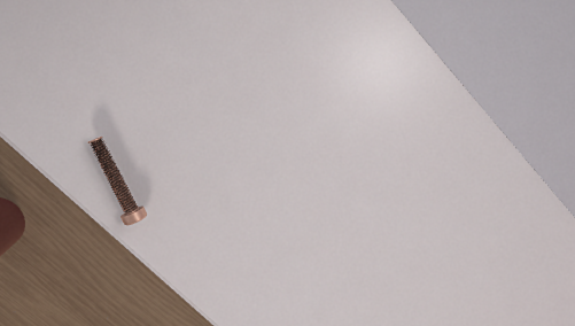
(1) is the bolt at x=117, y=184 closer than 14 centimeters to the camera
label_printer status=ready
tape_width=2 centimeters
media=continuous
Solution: no
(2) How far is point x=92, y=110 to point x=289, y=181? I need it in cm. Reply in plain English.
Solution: Estimated: 8 centimeters.
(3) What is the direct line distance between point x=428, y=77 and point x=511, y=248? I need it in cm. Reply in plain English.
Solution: Looks like 9 centimeters.
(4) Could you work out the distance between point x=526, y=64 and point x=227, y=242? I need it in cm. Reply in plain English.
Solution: 15 centimeters
